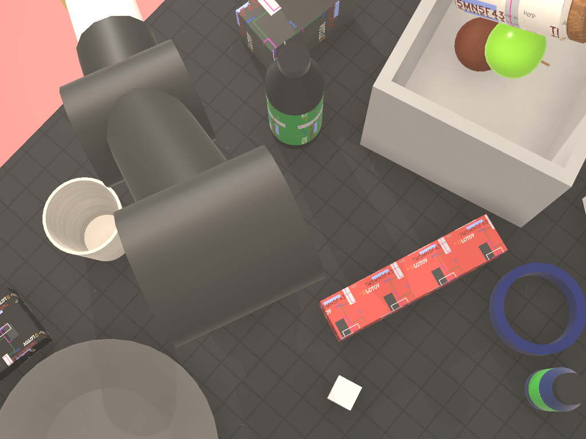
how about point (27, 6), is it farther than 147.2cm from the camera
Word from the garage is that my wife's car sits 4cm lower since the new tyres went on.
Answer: yes
